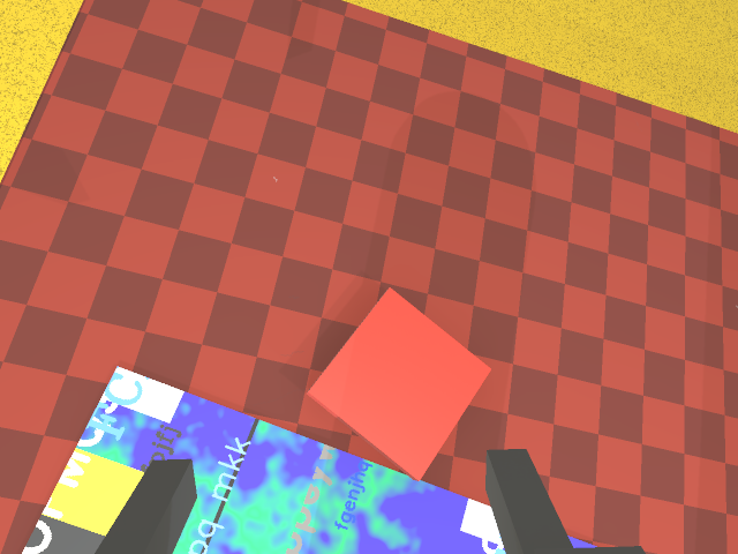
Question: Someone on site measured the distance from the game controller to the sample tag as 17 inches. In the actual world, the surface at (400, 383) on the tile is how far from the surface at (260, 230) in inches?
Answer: About 3.7 inches, straight-line.

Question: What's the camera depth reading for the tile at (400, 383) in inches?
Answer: 9.4 inches.

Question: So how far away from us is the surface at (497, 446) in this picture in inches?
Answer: 9.9 inches from the camera.

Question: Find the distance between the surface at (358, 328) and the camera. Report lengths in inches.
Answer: About 9.5 inches.

